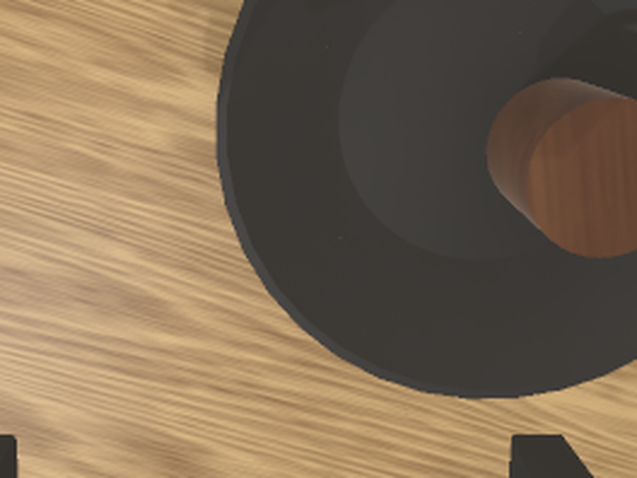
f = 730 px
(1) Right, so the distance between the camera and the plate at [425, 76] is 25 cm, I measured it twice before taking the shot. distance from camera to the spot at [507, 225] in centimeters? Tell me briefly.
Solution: The depth is 27.2 cm.
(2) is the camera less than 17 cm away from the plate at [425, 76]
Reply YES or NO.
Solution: NO.
